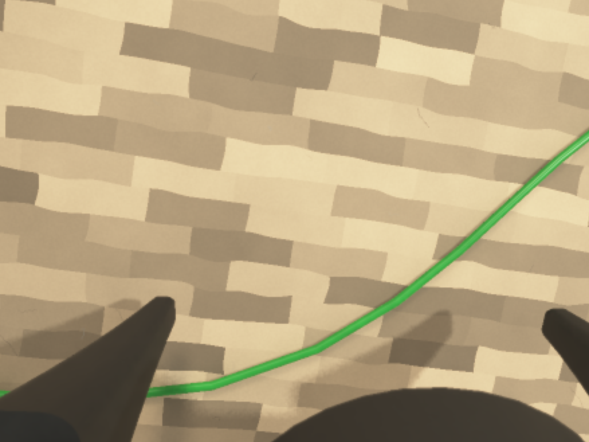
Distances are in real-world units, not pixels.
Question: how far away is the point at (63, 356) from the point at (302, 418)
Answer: roughly 3.3 inches

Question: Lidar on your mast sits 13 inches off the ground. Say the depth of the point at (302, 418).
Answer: roughly 6.7 inches

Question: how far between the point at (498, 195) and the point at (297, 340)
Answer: roughly 3.4 inches

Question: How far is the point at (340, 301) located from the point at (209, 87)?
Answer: roughly 3.3 inches

